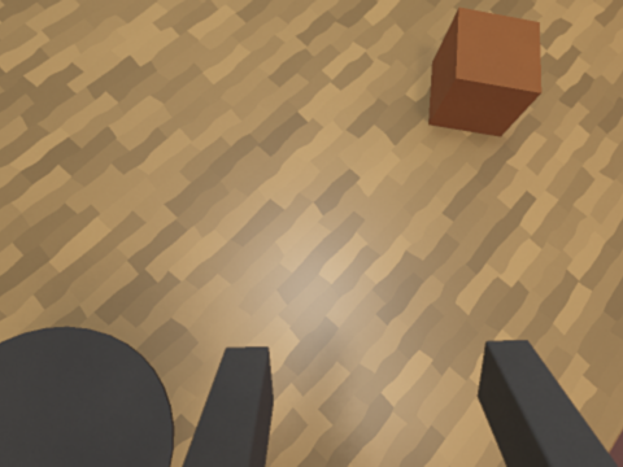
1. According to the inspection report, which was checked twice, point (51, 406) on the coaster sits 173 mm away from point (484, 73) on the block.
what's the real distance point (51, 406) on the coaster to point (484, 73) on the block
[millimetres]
173 mm
